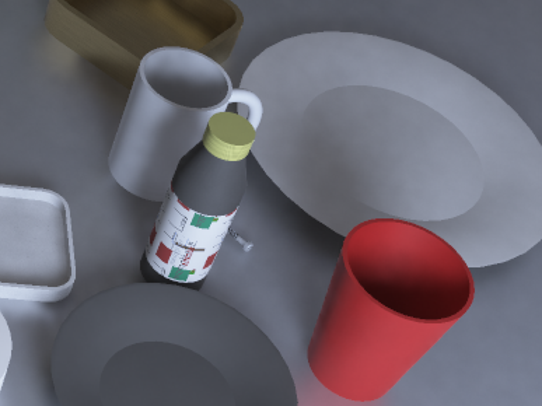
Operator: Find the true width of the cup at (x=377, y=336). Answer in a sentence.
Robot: Width-wise, the cup at (x=377, y=336) comes in at 7.7 centimetres.
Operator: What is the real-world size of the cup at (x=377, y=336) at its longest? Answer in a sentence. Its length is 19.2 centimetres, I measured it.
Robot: The overall length of the cup at (x=377, y=336) works out to 19.2 centimetres.
